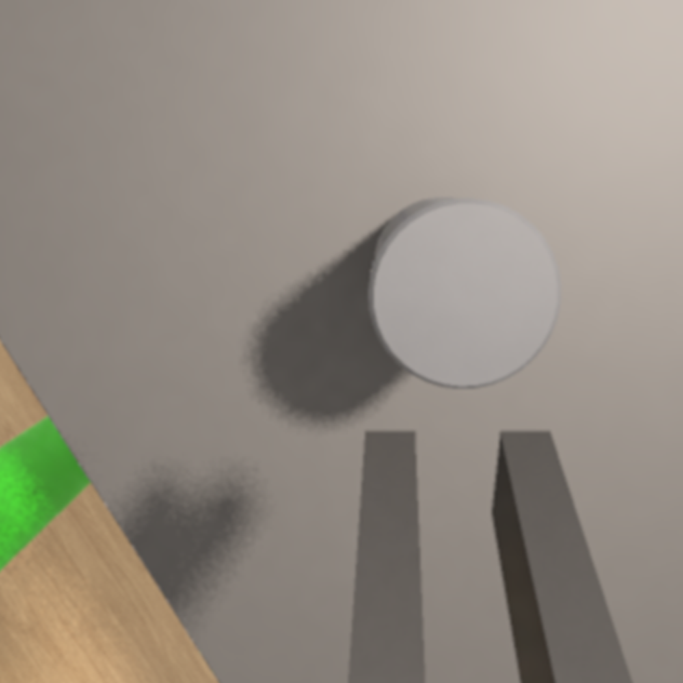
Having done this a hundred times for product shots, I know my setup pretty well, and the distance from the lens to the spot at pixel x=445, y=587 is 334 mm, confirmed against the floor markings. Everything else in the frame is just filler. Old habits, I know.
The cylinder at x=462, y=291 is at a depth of 193 mm.
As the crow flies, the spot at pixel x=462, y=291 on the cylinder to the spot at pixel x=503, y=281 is 14 mm.
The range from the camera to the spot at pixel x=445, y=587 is 334 mm.
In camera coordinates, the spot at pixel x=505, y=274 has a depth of 191 mm.
